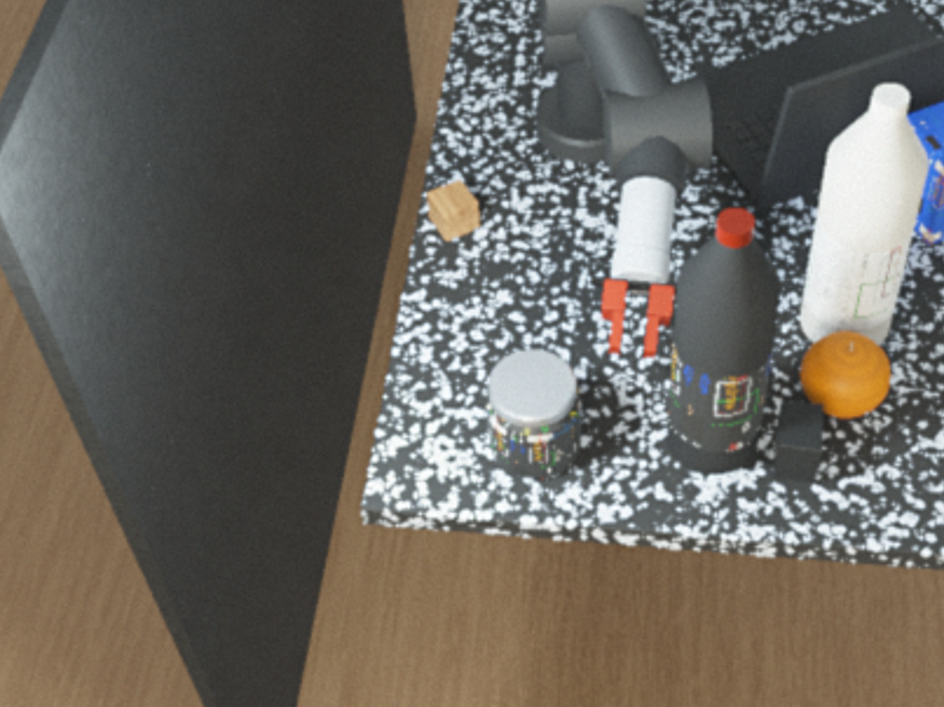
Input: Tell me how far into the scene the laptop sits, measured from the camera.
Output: 4.9 feet.
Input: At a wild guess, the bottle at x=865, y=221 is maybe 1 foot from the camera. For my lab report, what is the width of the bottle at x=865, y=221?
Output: 0.3 feet.
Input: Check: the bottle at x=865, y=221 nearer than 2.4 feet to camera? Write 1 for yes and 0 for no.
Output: 0
